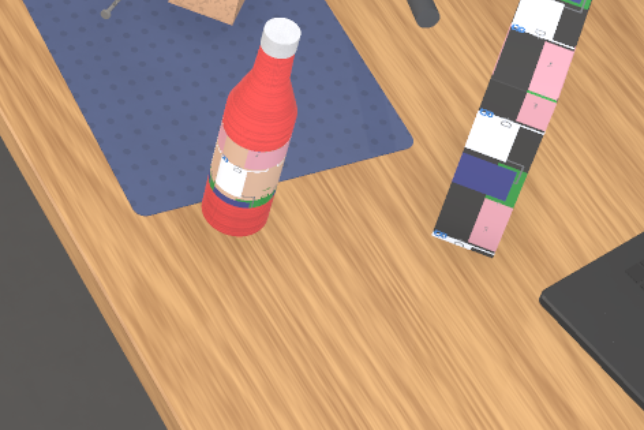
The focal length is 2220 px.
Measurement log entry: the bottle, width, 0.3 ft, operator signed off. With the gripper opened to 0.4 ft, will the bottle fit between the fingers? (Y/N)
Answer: Y
